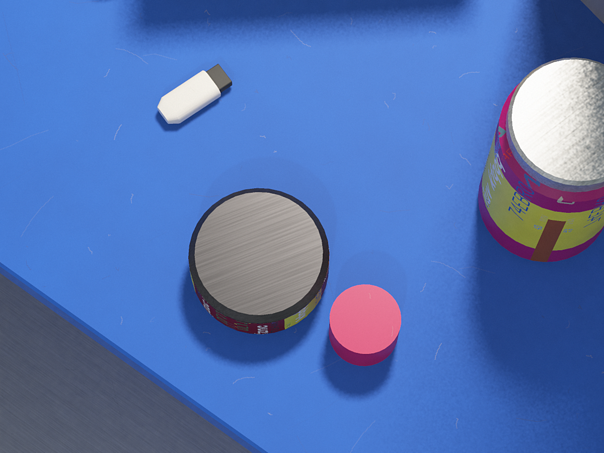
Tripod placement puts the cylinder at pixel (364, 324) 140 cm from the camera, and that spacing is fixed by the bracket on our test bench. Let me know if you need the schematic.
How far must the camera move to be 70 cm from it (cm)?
70
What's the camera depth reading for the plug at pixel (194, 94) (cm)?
149
